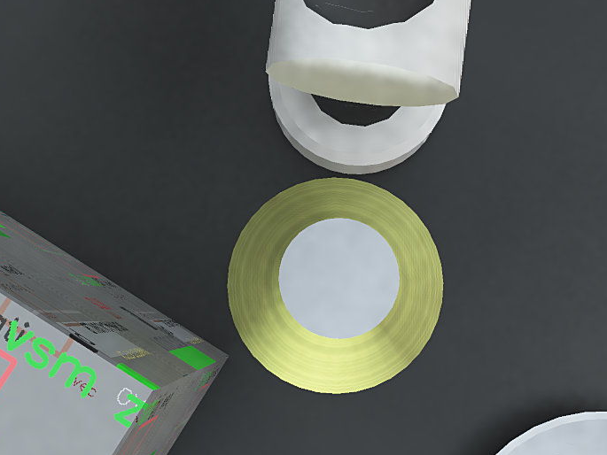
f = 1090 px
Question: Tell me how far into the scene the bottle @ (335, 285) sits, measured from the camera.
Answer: 270 millimetres

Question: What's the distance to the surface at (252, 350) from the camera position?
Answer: 326 millimetres

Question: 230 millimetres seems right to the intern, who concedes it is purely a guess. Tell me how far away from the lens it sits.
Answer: 326 millimetres

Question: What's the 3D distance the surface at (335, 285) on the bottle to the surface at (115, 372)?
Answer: 57 millimetres

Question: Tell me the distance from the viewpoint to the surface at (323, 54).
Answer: 290 millimetres

